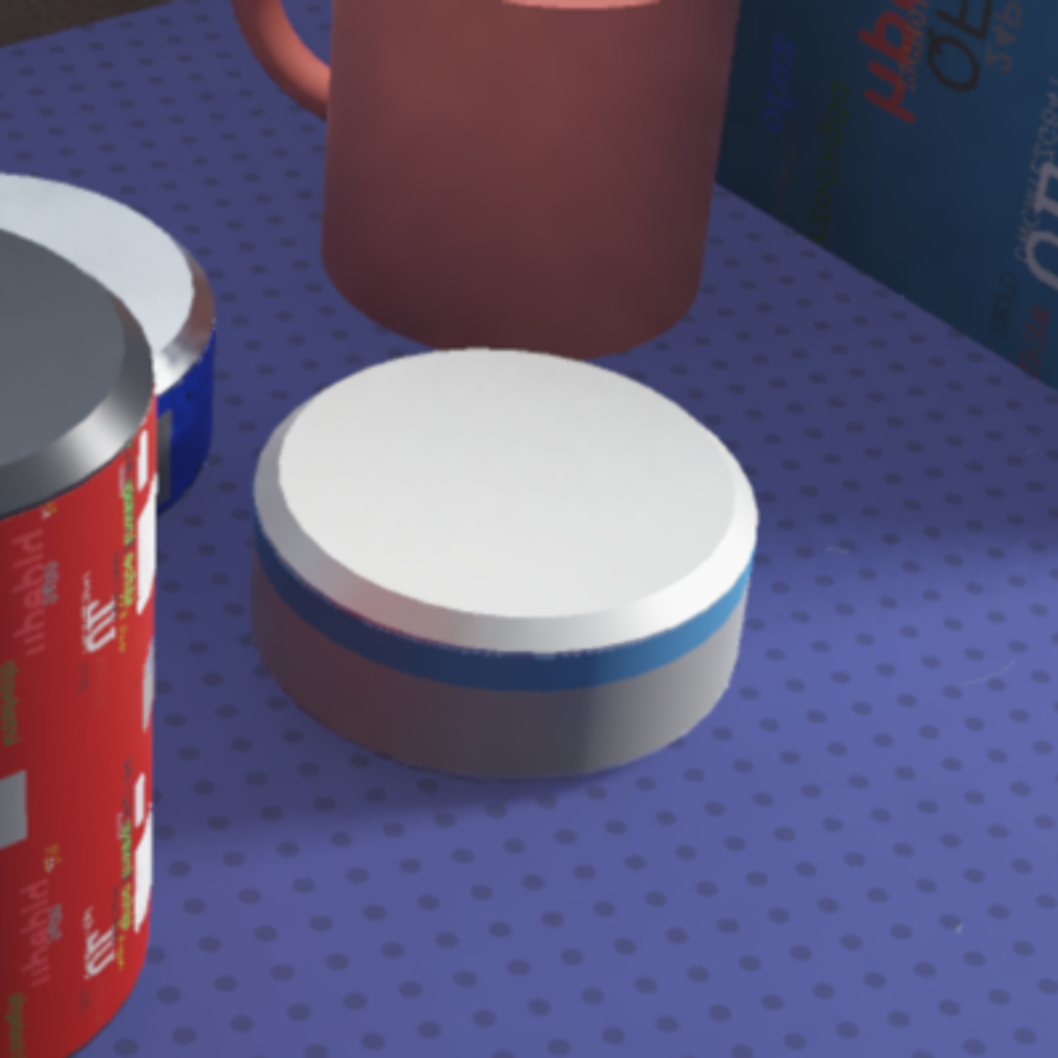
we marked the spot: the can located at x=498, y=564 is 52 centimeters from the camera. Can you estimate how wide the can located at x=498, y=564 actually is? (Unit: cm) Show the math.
Depth = 52.0 cm, as given
Endpoints: (251, 566), (750, 566)
Apparent span = 750 - 251 = 499 px
Focal length ≈ 3140 px
Real span = depth × apparent span / focal length = 52.0 × 499 / 3140 = 8.3 cm
